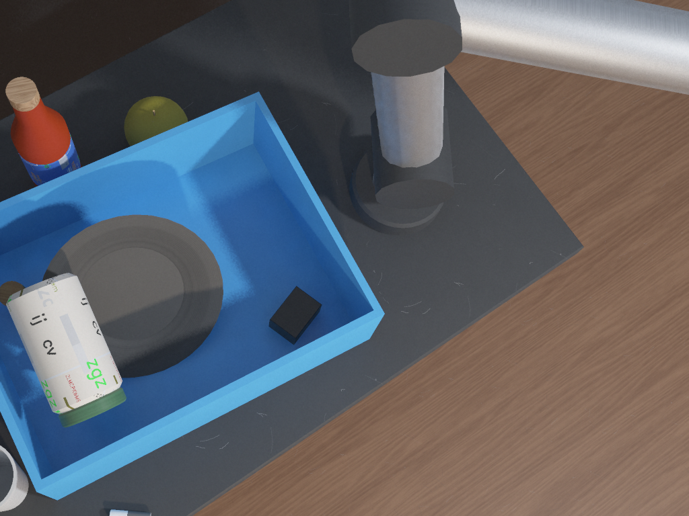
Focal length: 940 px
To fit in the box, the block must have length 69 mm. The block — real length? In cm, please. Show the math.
Distance: about 111.0 cm
Edges: (279, 334), (309, 296)
Apparent size = sqrt((309 - 279)^2 + (334 - 296)^2) = 48 px
Real size = distance * apparent size / focal length = 111.0 * 48 / 940 = 5.7 cm
